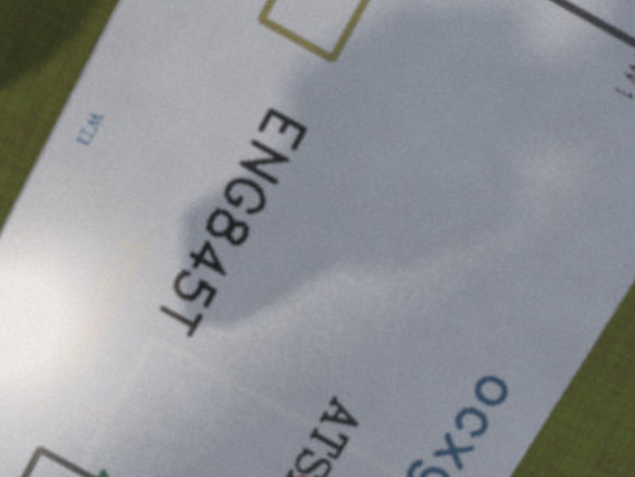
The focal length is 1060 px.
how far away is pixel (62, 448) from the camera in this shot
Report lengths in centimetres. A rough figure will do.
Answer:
23 cm
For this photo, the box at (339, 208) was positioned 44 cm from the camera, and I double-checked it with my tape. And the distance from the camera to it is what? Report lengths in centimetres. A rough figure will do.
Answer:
44 cm
